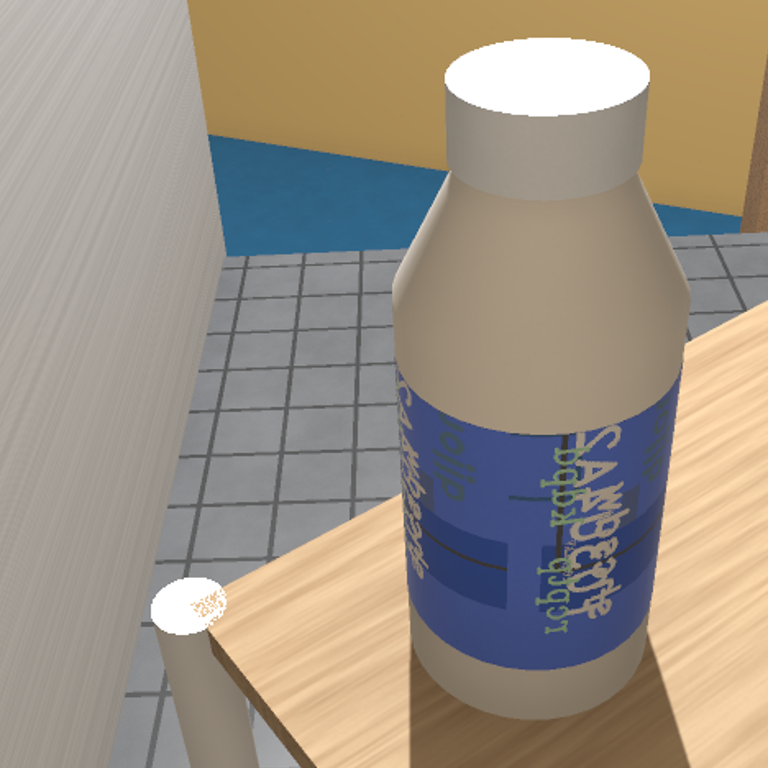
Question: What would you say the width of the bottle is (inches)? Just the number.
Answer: 1.8

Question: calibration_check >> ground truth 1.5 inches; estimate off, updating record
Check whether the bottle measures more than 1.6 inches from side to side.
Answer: no

